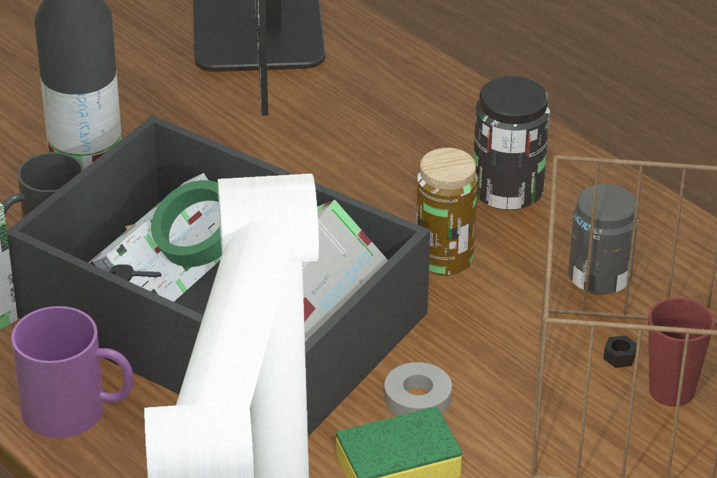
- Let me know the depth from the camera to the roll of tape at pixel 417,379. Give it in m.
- Close to 2.29 m.
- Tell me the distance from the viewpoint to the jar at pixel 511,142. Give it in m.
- It's roughly 2.46 m from the lens.
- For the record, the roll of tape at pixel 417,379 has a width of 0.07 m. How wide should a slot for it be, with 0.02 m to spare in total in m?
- It works out to 0.09 m.
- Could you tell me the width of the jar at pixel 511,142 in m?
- 0.08 m wide.
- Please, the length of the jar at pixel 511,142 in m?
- 0.16 m.
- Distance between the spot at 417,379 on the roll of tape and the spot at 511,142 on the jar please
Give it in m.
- I get 0.33 m.
